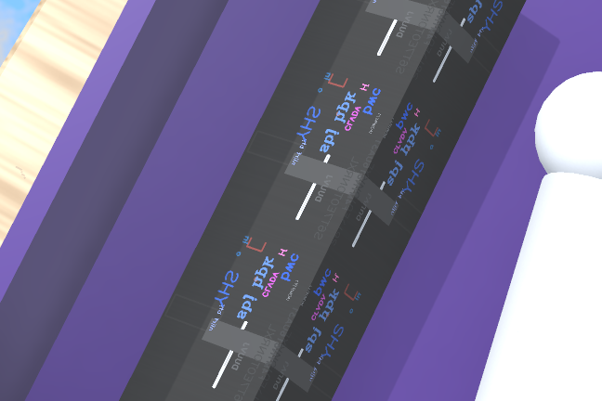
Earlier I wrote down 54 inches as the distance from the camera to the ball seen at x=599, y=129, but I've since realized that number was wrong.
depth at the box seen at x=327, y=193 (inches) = 36.6
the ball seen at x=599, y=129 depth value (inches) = 37.2
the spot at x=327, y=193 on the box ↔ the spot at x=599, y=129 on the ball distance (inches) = 3.4
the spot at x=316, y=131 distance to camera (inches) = 37.1
